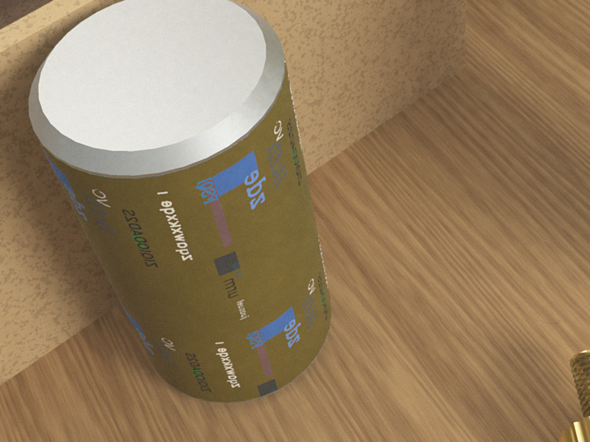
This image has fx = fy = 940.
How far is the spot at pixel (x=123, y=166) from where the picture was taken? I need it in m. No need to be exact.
0.22 metres
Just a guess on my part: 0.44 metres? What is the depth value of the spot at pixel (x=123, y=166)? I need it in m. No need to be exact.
0.22 metres
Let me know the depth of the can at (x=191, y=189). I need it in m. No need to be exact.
0.22 metres
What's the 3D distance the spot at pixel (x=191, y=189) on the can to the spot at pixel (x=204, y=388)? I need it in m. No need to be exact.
0.1 metres
